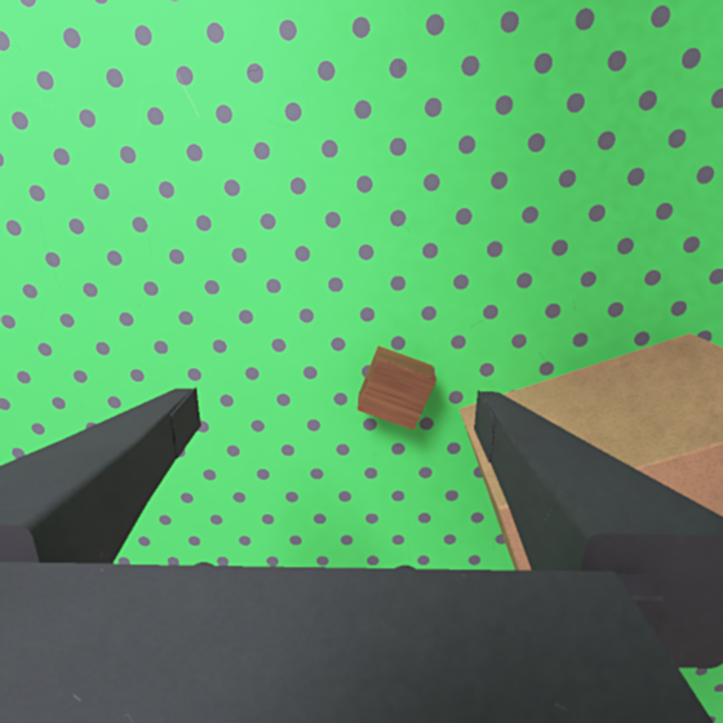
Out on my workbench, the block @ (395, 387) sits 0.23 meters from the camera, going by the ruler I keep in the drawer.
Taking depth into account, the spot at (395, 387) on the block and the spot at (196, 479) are 0.13 meters apart.
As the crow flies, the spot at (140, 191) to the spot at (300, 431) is 0.141 meters.
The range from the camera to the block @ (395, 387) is 0.23 meters.
